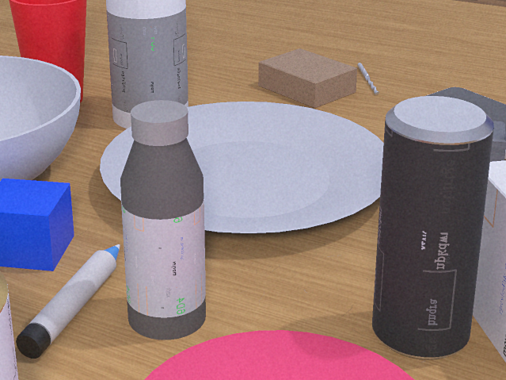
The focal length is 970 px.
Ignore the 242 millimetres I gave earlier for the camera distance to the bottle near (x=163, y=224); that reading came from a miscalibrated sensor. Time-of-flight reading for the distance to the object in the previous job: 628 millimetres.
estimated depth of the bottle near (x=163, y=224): 507 millimetres
